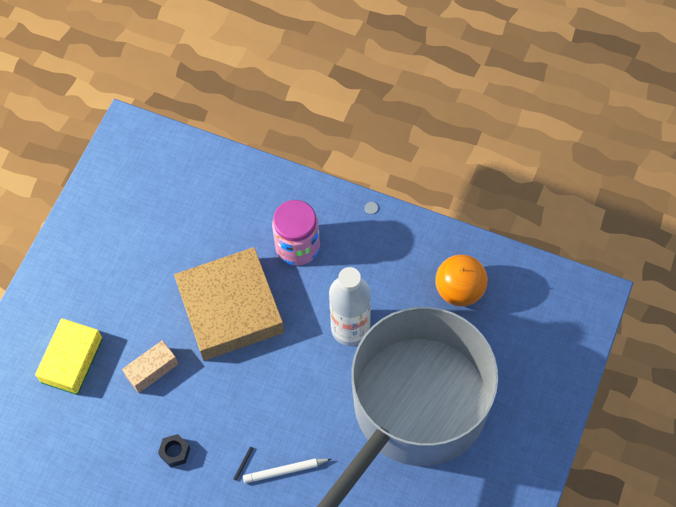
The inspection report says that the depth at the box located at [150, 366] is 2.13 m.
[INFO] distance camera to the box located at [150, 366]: 2.13 m
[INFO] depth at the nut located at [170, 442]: 2.1 m
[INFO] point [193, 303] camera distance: 2.17 m
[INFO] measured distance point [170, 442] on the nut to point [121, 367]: 0.17 m
